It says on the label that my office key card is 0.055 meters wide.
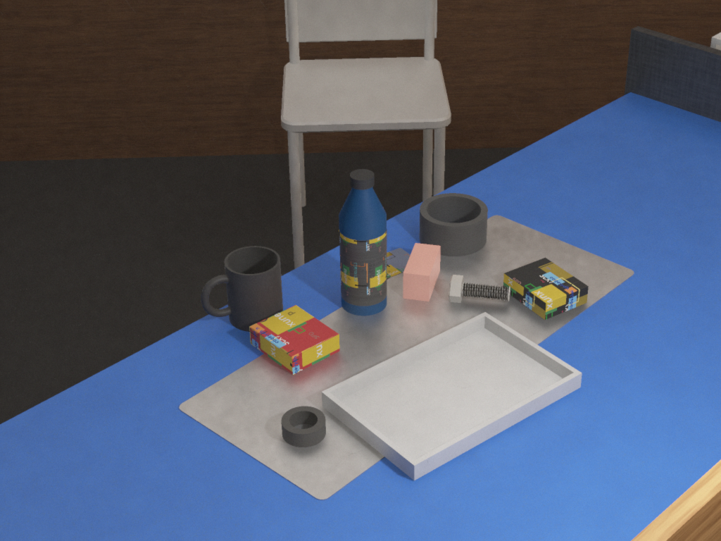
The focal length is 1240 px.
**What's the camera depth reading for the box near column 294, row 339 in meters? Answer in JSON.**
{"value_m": 1.51}

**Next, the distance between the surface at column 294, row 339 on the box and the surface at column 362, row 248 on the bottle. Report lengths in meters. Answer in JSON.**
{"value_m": 0.14}

